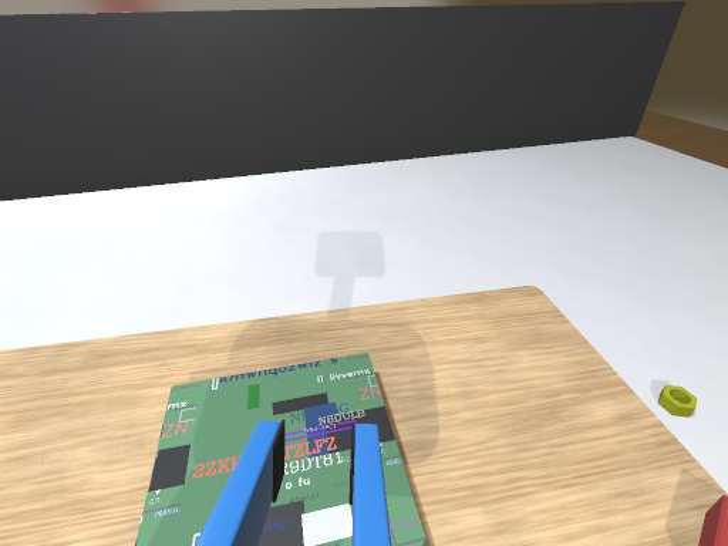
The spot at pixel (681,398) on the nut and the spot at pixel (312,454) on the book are 270 millimetres apart.
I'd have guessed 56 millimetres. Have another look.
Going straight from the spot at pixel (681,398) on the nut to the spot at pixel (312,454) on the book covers 270 millimetres.
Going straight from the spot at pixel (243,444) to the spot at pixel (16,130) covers 620 millimetres.
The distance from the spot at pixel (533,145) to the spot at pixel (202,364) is 752 millimetres.
